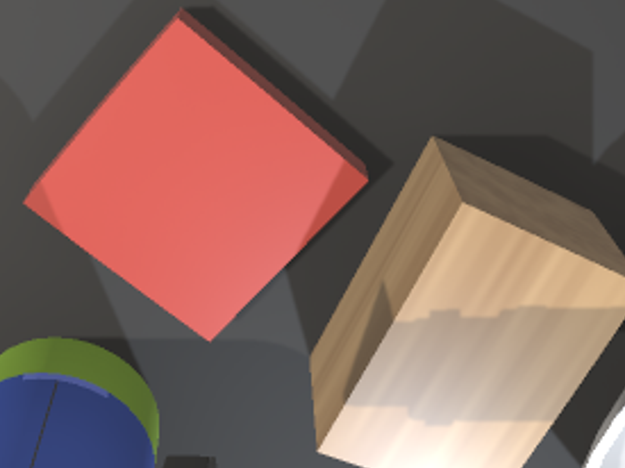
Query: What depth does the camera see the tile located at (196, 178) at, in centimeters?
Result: Approx. 19.5 cm
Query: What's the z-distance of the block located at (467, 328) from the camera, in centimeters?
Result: Approx. 18.2 cm
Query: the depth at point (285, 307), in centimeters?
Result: Approx. 21.9 cm
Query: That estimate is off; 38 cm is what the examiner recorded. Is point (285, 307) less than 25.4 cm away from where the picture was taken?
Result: No
